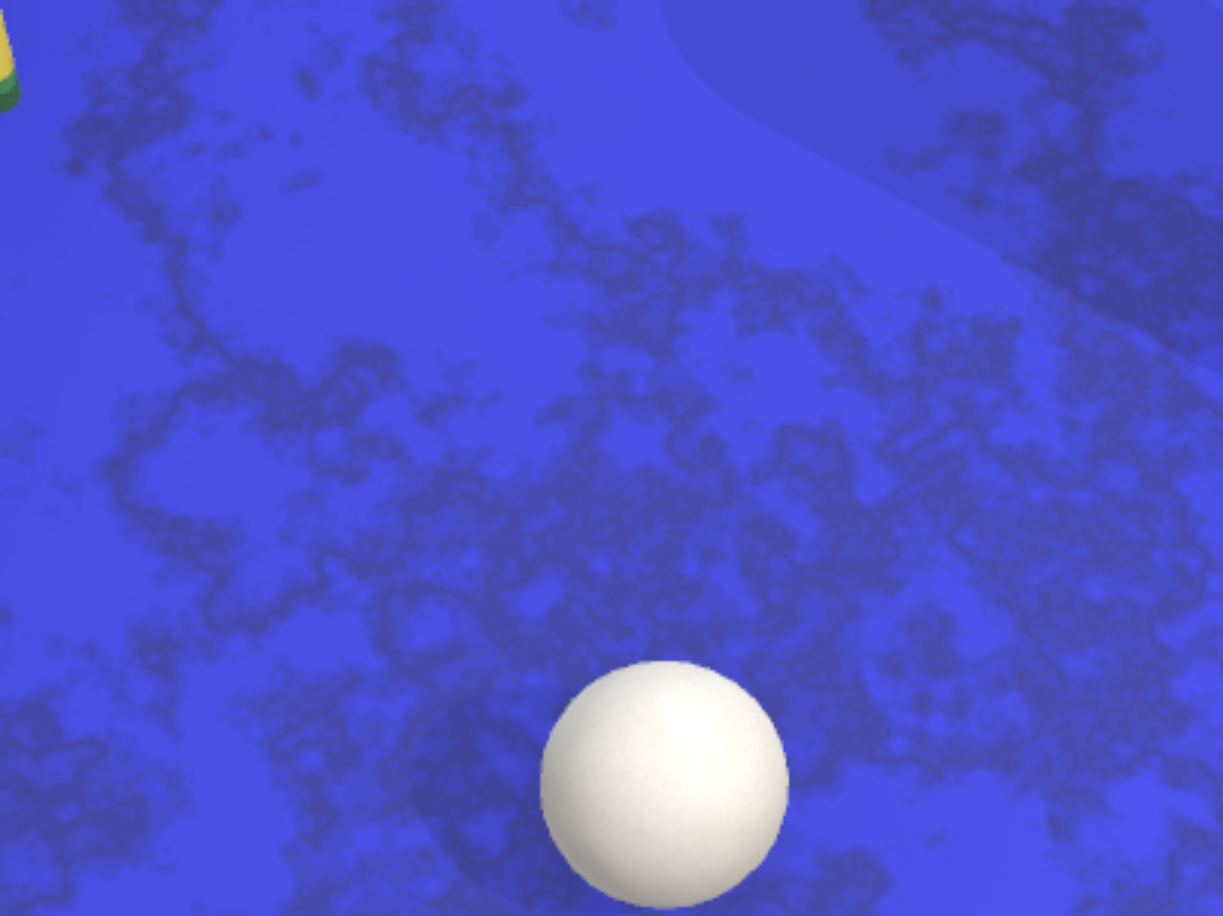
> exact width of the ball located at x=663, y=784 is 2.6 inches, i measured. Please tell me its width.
2.6 inches.
